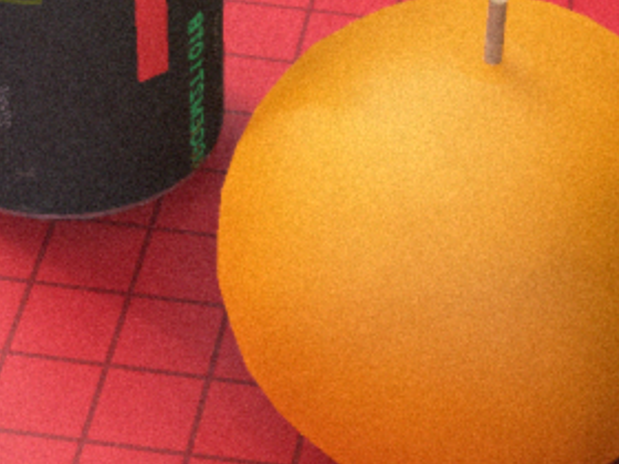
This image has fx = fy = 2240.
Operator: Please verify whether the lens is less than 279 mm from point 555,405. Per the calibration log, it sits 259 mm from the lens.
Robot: yes
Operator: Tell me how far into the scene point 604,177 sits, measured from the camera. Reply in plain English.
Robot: The camera is 257 mm from point 604,177.
